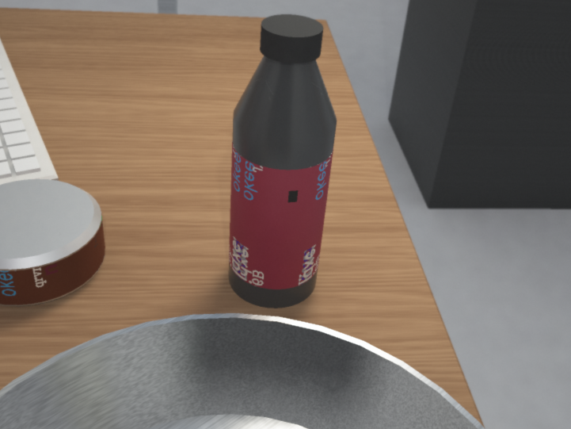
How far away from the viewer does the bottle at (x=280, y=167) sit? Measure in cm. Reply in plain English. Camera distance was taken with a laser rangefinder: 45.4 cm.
45.4 cm from the camera.

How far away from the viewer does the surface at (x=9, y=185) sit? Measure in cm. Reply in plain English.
The depth is 55.9 cm.

